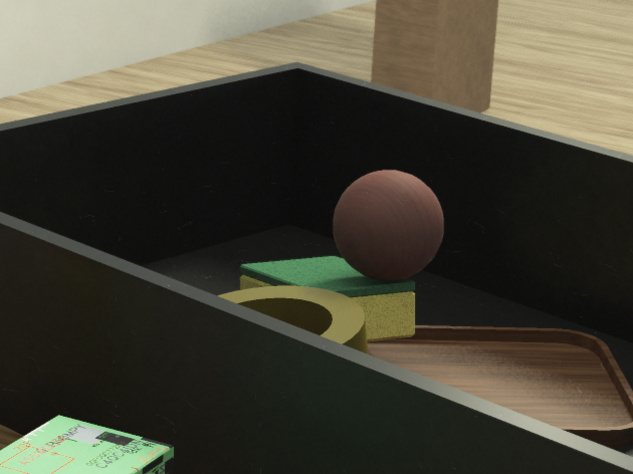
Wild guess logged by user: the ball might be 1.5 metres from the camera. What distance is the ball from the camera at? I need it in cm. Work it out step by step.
Physical span ≈ 6.5 cm
Endpoints: (348, 264), (426, 186)
Span in the image = √((426 − 348)² + (264 − 186)²) = 110 px
Focal length ≈ 2210 px
Depth = focal length × physical span ÷ span in the image = 2210 × 6.5 ÷ 110 = 130.6 cm
